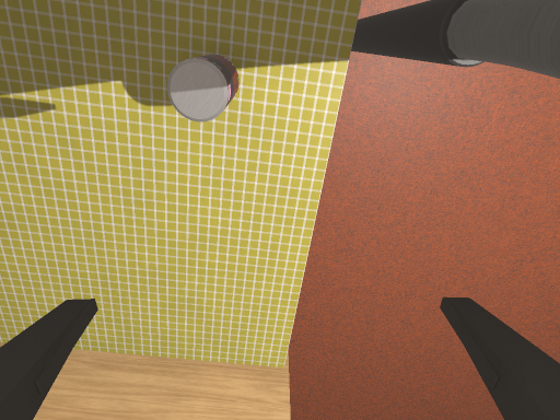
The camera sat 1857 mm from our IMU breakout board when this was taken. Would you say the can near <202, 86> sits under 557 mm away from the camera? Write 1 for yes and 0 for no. 1
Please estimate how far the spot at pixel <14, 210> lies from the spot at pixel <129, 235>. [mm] 188 mm
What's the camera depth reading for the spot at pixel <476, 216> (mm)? 1462 mm
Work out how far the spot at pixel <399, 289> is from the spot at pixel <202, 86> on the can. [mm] 1537 mm
